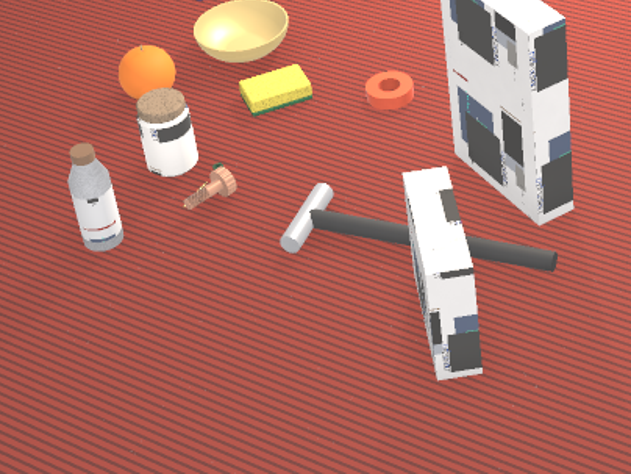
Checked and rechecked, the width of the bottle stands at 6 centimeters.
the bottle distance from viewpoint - 258 centimeters.
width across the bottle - 6 centimeters.
